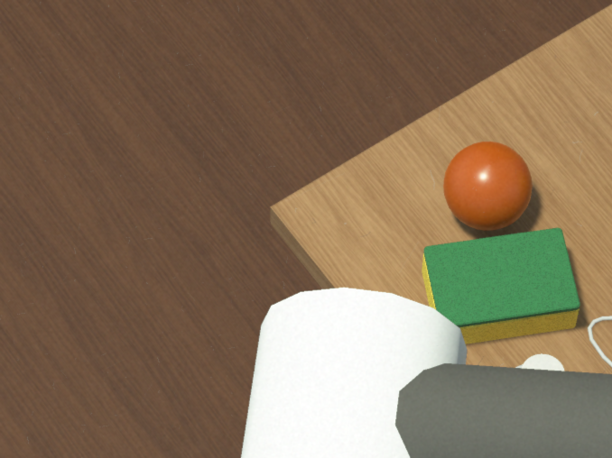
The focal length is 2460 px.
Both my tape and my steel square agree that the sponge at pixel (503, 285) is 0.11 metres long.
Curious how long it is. 0.11 metres.
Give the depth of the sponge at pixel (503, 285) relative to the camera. 1.85 metres.
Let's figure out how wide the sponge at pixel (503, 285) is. 0.08 metres.
